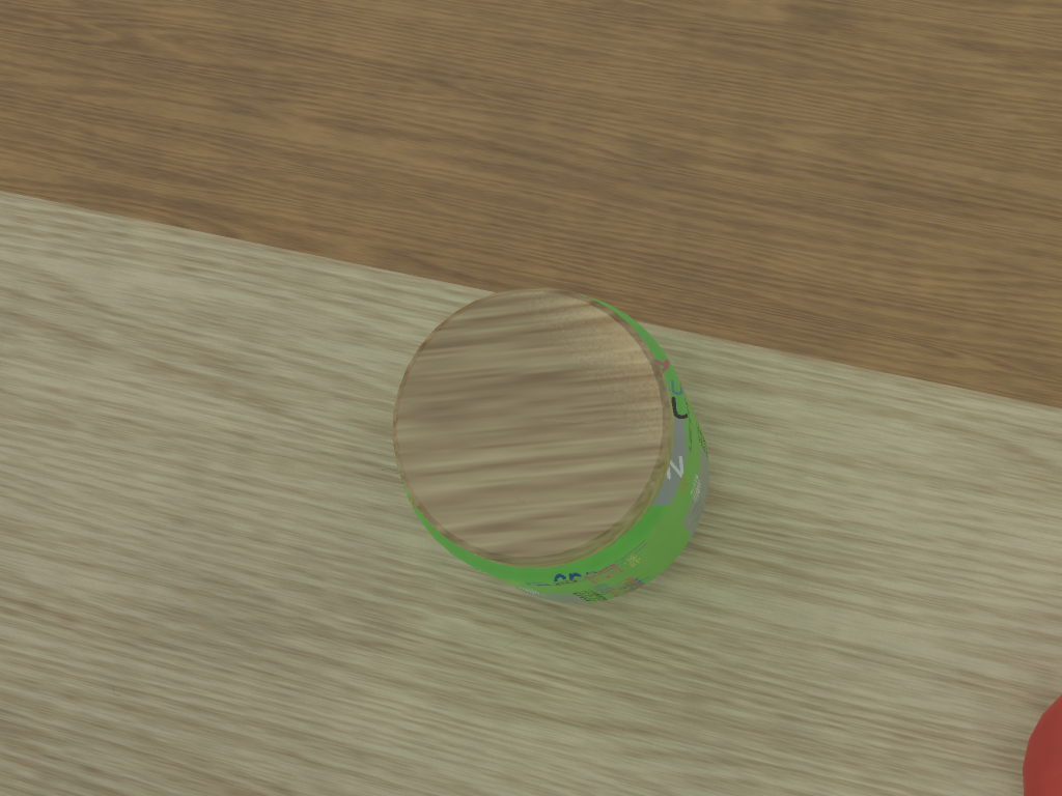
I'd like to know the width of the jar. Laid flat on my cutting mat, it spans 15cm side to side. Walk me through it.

Real size = 15.0 cm (your figure)
Answer: 15.0 cm
